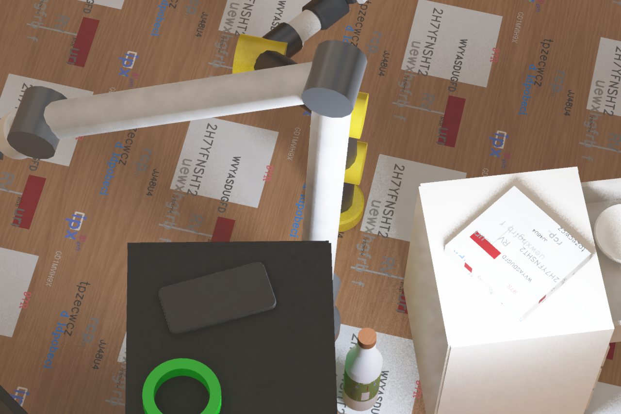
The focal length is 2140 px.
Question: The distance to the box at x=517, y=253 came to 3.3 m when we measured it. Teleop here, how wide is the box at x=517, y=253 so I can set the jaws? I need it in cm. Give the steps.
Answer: Distance ≈ 330.0 cm (from the question)
Endpoints: (478, 217), (557, 289)
Size in pixels = √((557 - 478)² + (289 - 217)²) = 107 px
Physical size = distance · size in pixels / focal length = 330.0 · 107 / 2140 = 16.5 cm
